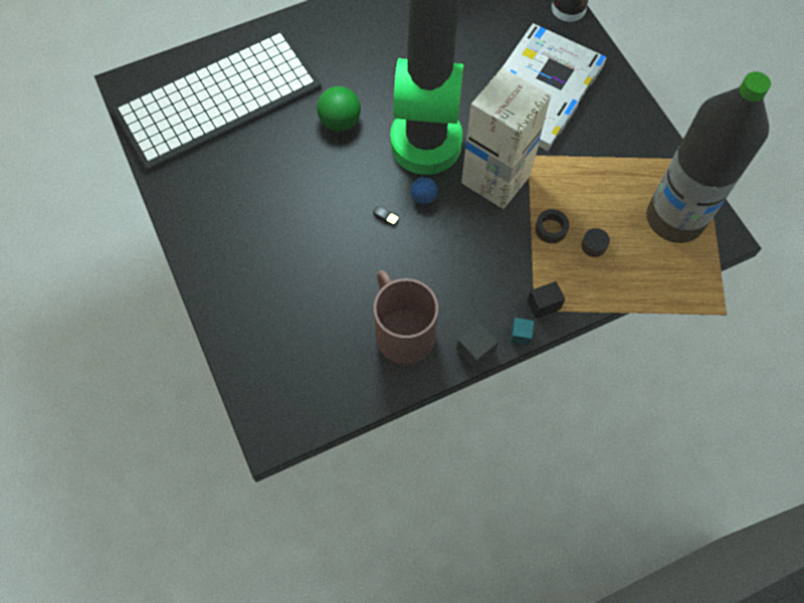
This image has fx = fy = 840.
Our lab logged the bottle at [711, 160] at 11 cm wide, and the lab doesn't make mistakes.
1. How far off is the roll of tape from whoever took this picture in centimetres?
158
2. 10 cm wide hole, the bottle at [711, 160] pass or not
No
